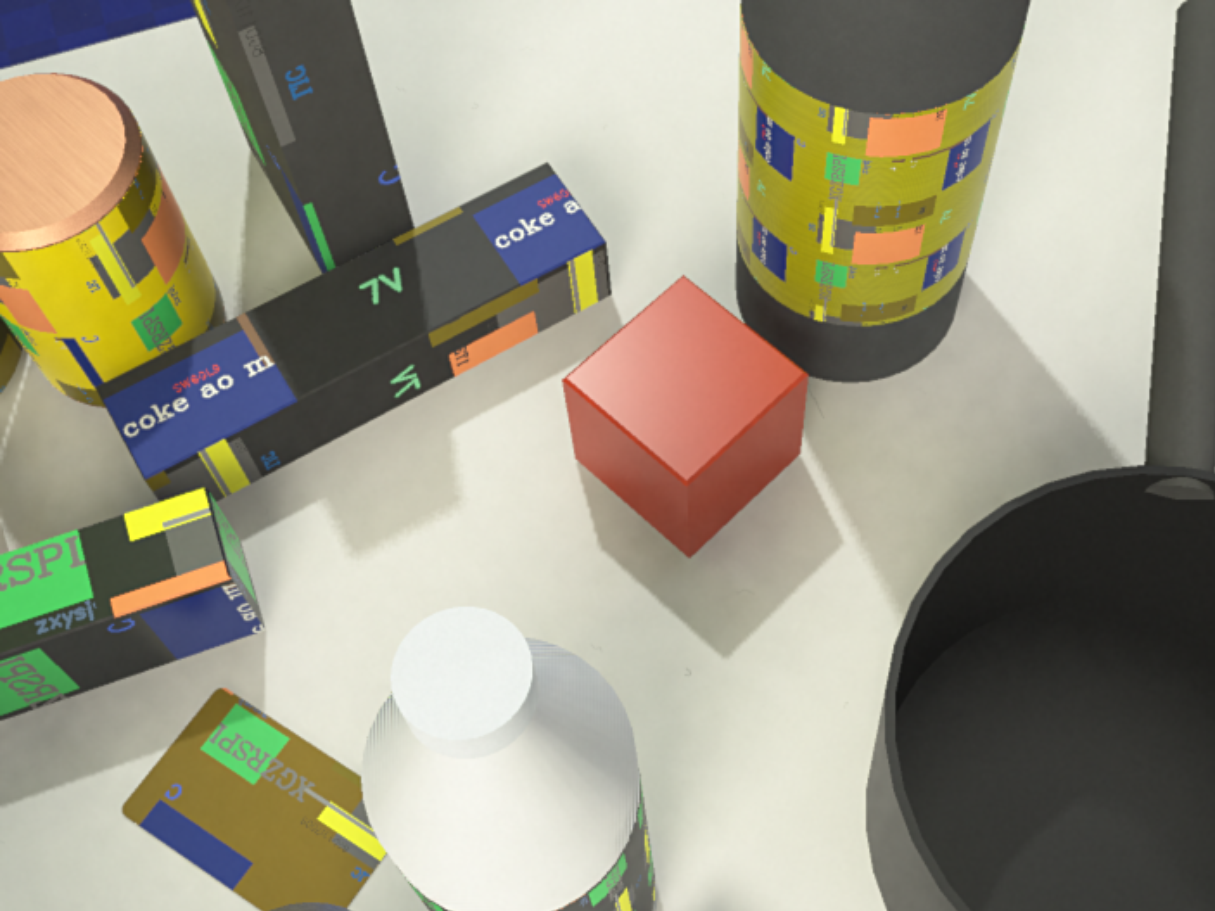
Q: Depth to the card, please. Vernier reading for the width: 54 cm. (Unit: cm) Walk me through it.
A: 54 cm can't be right, so I'll go by the picture.
Physical span: about 5.4 cm
Edge pixels: (218, 881), (313, 745)
Span in the image = sqrt((313 - 218)^2 + (881 - 745)^2) = 166 px
Focal length: about 1610 px
Depth = focal length * physical span / span in the image = 1610 * 5.4 / 166 = 52.4 cm
